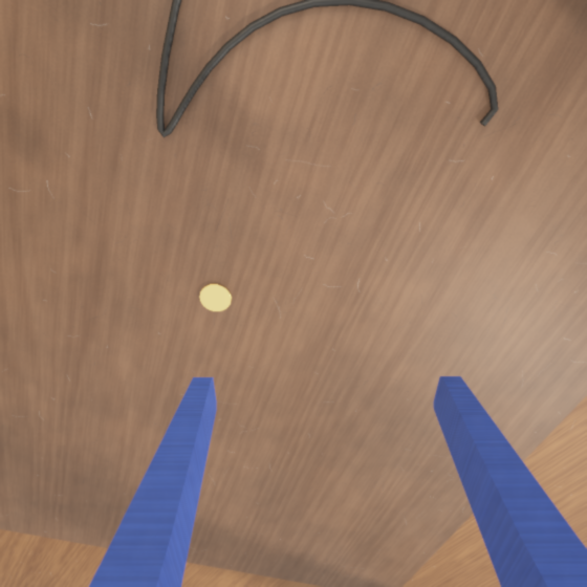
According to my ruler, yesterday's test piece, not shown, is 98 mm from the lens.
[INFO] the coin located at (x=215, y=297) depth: 241 mm
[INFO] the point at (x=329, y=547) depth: 382 mm
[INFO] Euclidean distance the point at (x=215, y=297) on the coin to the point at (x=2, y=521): 320 mm
